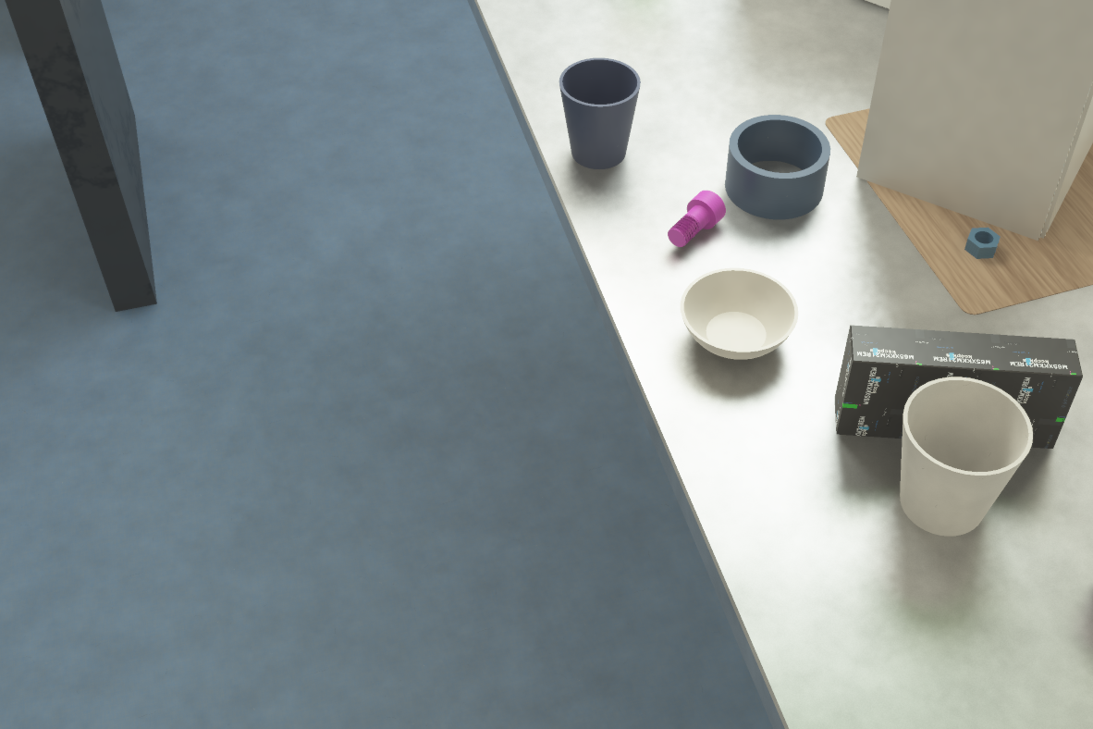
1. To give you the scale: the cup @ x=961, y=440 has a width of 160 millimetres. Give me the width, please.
160 millimetres
